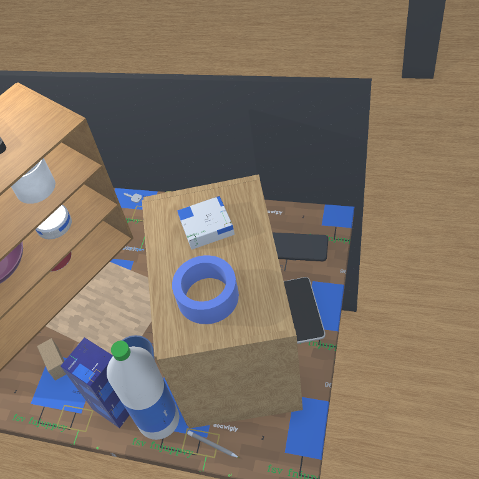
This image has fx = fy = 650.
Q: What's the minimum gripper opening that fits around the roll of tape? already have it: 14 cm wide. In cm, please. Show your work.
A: Physical size ≈ 14.0 cm (given)
No estimate is needed, so the answer is 14.0 cm.
